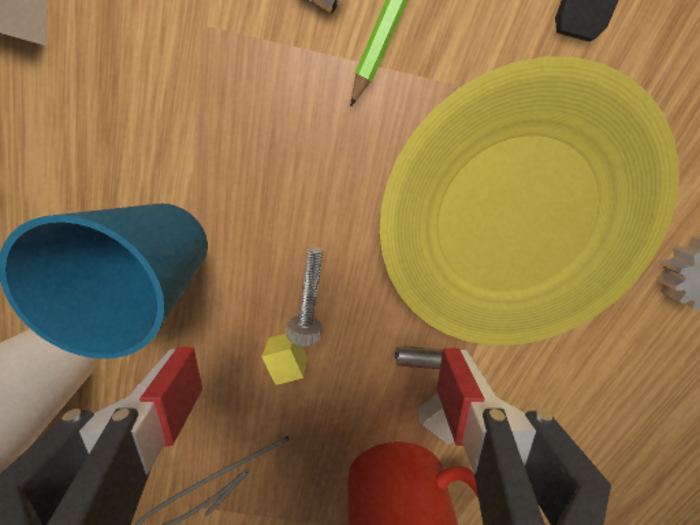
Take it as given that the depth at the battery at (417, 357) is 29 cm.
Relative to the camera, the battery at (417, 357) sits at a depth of 29 cm.
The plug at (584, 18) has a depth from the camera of 20.7 cm.
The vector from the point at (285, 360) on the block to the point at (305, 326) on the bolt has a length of 3.4 cm.
